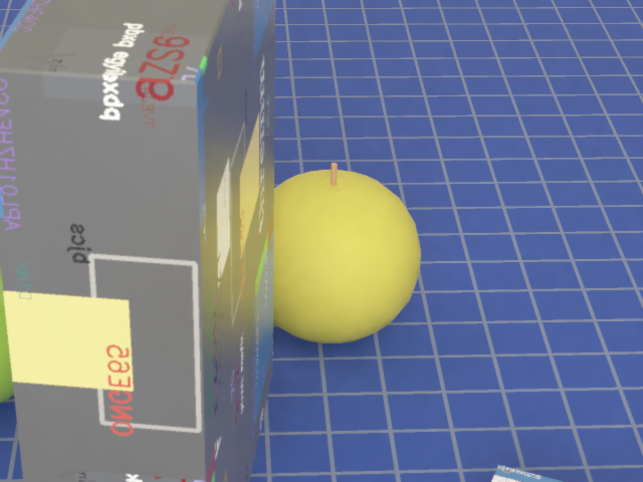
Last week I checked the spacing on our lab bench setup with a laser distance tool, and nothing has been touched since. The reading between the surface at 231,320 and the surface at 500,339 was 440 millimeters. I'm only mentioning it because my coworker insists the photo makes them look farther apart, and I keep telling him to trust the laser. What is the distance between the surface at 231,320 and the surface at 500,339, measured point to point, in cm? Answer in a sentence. I get 44 cm.
